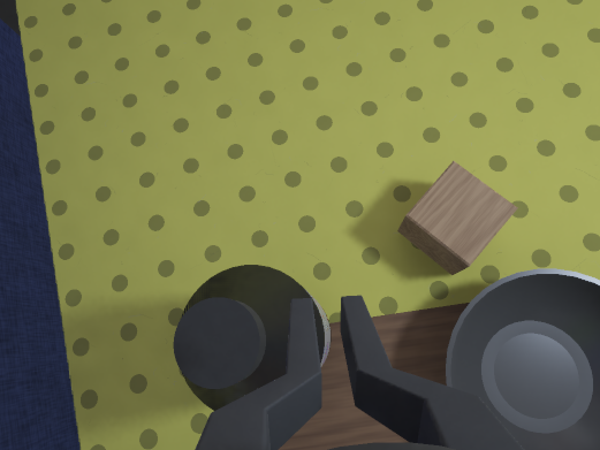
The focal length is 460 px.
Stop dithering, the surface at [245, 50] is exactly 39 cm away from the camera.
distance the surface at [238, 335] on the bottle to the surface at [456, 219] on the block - 18 cm
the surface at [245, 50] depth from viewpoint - 39 cm
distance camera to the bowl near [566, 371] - 31 cm
